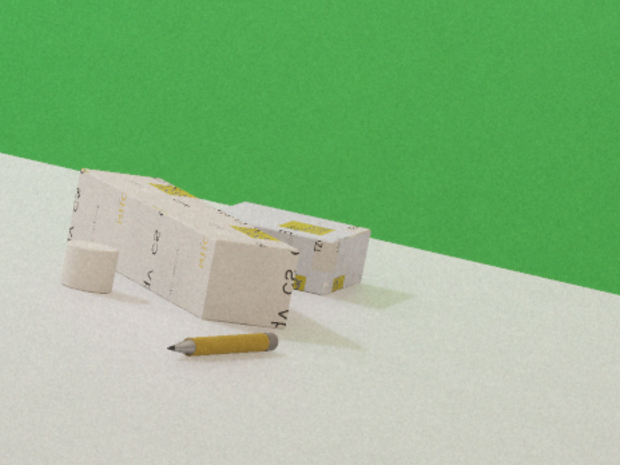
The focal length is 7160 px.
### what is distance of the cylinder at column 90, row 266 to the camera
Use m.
approximately 3.6 meters

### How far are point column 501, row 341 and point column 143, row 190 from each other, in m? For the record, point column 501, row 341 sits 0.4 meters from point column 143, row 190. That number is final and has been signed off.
0.4 meters

